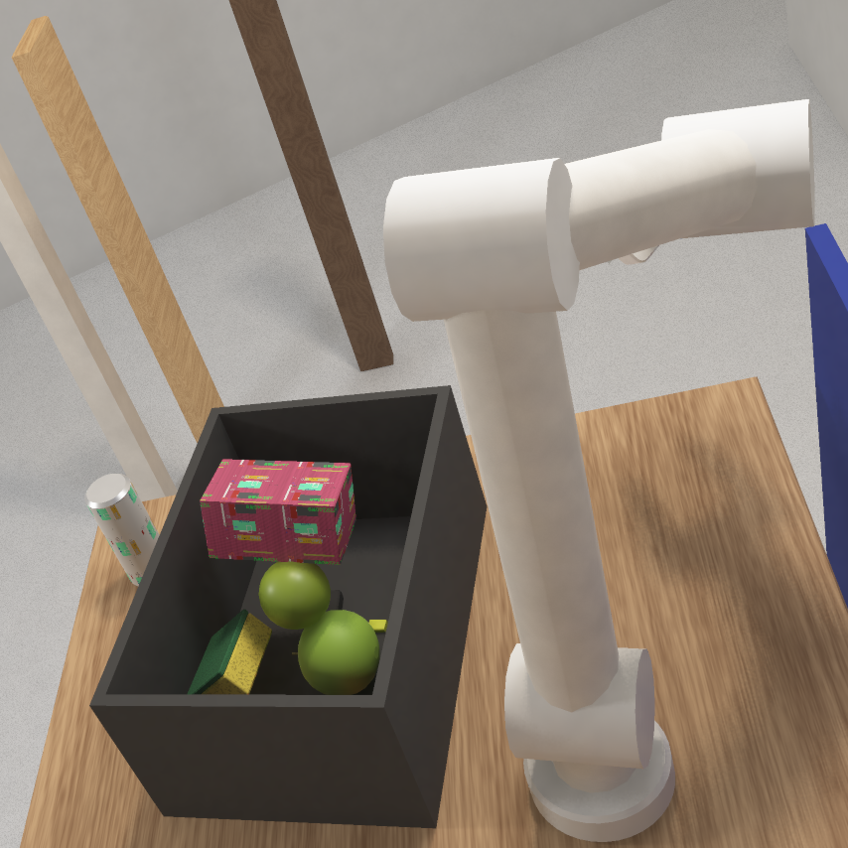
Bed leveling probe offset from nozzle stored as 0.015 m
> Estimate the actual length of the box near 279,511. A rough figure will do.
About 0.14 m.
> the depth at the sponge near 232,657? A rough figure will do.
About 1.14 m from the camera.
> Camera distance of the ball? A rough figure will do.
Roughly 1.11 m.
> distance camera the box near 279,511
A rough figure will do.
1.11 m.
